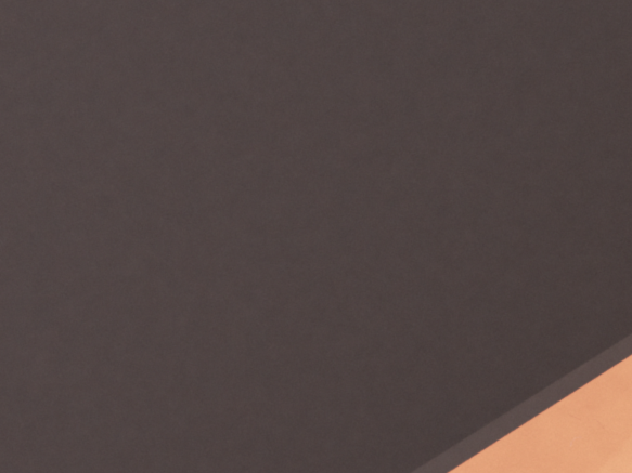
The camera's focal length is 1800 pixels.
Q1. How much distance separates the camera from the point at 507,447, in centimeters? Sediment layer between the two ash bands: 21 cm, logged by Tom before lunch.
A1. Roughly 80.5 cm.

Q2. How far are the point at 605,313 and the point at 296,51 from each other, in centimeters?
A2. About 22.2 cm apart.

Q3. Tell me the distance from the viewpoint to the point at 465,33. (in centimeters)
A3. It's 54.1 cm away.

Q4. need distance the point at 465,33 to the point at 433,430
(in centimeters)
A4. My estimate is 14.2 cm.

